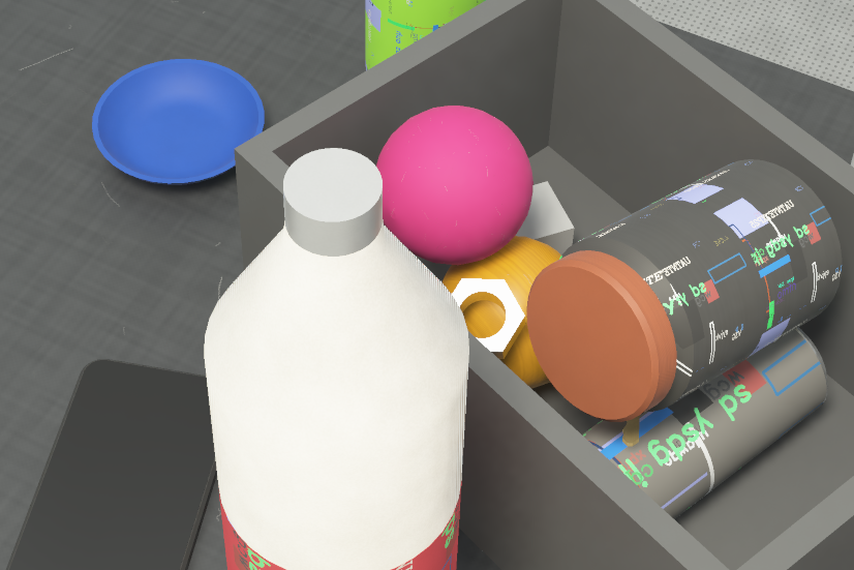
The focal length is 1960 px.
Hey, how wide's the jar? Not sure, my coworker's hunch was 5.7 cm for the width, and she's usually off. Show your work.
Depth ≈ 80.9 cm
Opposite edges: (641, 209), (727, 369)
Size in the image = sqrt((727 - 641)^2 + (369 - 209)^2) = 182 px
Physical size = depth * size in the image / focal length = 80.9 * 182 / 1960 = 7.5 cm
